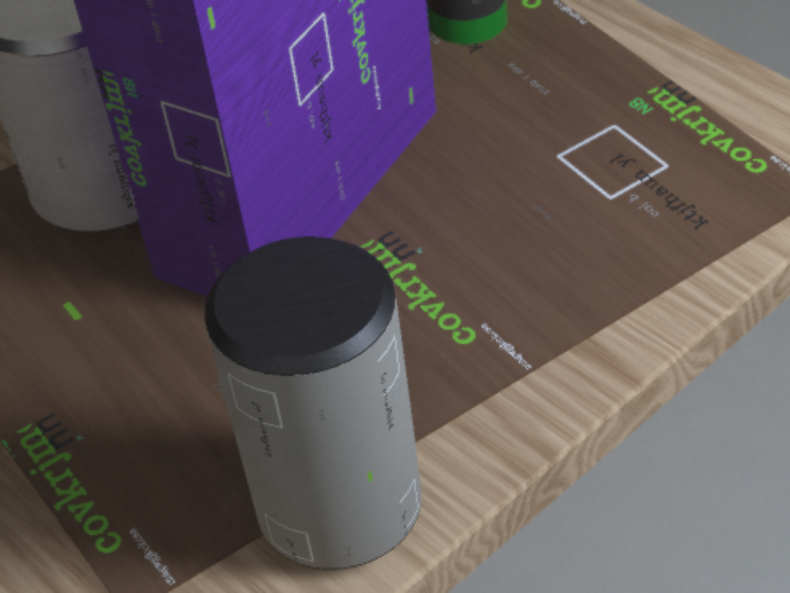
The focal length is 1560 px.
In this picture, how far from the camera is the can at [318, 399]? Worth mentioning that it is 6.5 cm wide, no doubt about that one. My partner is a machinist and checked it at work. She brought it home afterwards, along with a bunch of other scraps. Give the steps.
Physical size ~ 6.5 cm, as given
Edge pixels: (233, 424), (406, 381)
Size in pixels = sqrt((406 - 233)**2 + (424 - 381)**2) = 178 px
Depth = focal length * physical size / size in pixels = 1560 * 6.5 / 178 = 57.0 cm
